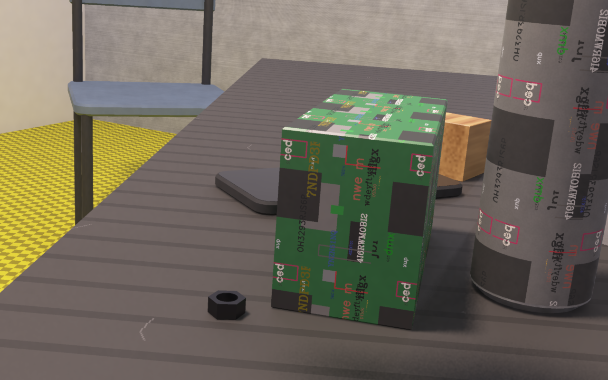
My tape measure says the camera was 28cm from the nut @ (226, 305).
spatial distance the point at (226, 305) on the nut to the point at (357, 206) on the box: 6.2cm
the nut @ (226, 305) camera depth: 28cm
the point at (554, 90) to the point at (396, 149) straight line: 6.8cm
